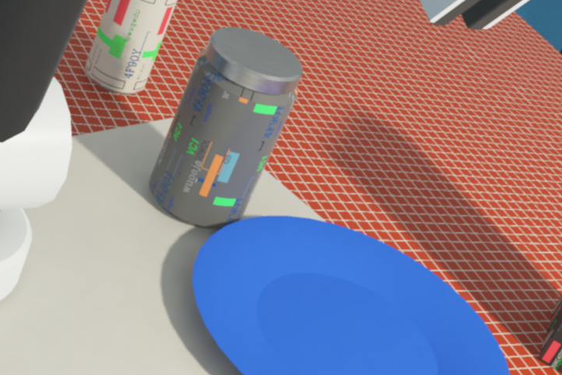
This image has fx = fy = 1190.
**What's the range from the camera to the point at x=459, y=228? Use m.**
~1.044 metres

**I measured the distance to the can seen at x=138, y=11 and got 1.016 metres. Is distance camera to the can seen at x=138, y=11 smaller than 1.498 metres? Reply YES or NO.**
YES

